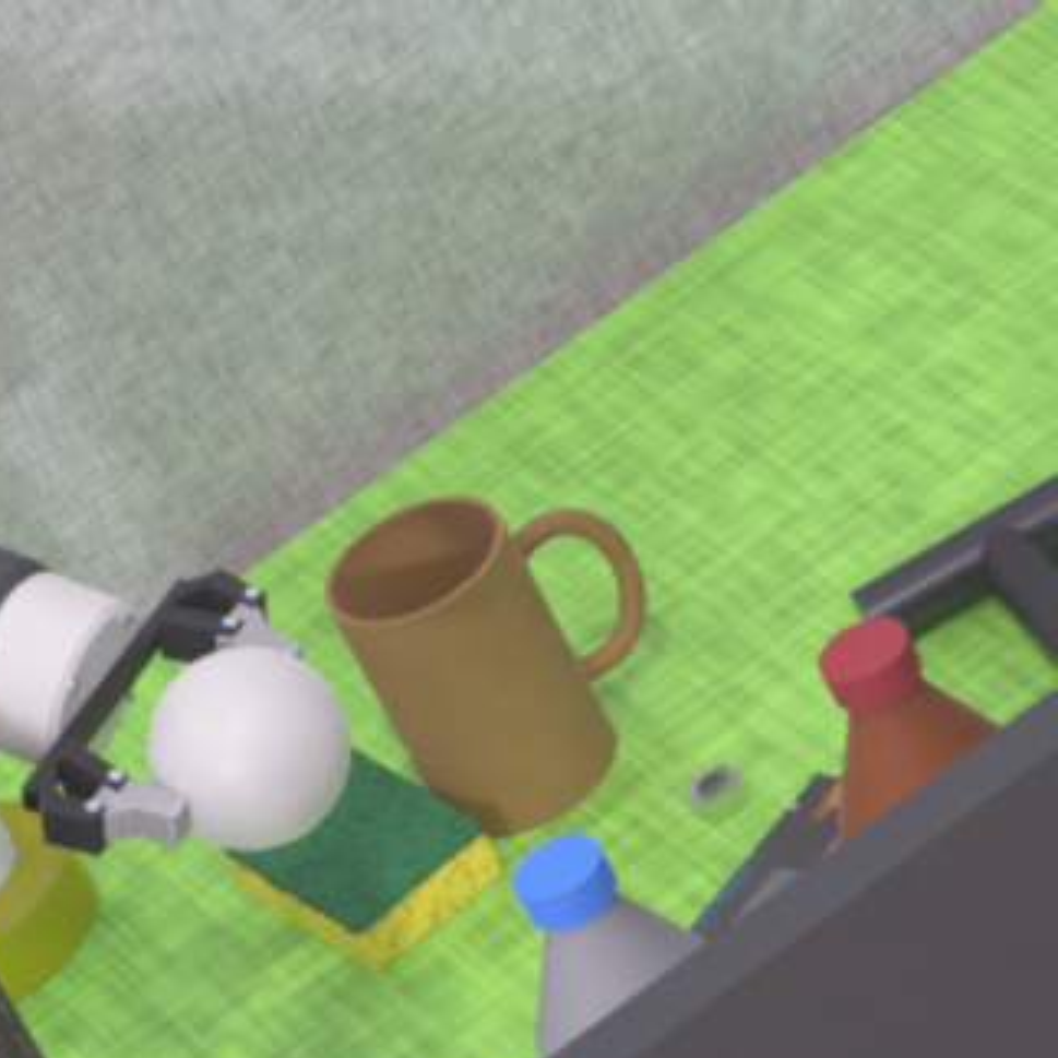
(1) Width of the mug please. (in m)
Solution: 0.11 m.
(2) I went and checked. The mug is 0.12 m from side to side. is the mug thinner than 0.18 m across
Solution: Yes.
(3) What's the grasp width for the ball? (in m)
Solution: 0.07 m.
